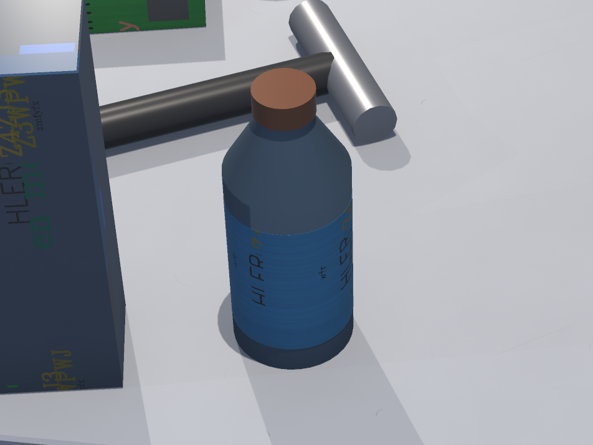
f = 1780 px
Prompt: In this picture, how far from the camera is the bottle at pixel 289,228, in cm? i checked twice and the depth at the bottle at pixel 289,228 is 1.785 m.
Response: 178.5 cm

